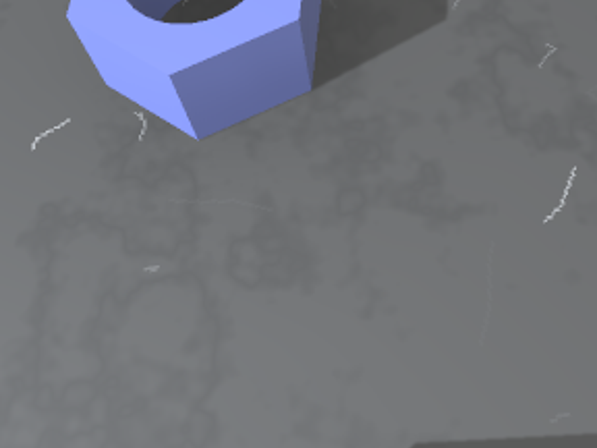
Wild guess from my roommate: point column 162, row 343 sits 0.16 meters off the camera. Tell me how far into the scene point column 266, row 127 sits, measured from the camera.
Roughly 0.142 meters.
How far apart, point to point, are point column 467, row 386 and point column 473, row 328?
Roughly 0.009 meters.
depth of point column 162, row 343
Roughly 0.128 meters.
